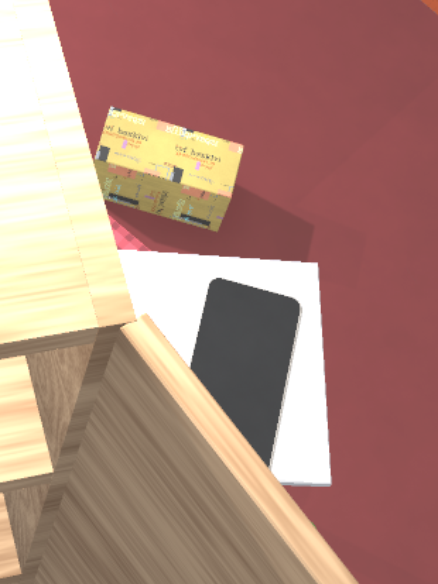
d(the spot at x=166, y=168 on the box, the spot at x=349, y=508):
0.34 meters
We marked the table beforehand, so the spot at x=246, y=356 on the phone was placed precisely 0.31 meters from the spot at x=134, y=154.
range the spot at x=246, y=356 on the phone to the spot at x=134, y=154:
0.31 meters
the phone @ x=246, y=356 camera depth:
1.24 meters
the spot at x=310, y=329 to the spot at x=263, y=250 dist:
0.28 meters
